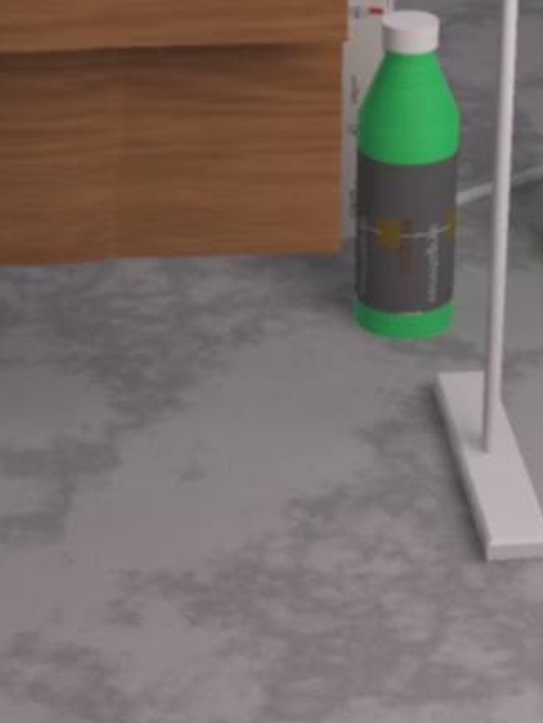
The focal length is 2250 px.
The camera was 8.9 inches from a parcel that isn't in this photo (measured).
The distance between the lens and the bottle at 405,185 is 46.7 inches.
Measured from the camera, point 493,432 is 43.1 inches away.
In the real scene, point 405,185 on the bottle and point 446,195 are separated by 1 inch, point to point.
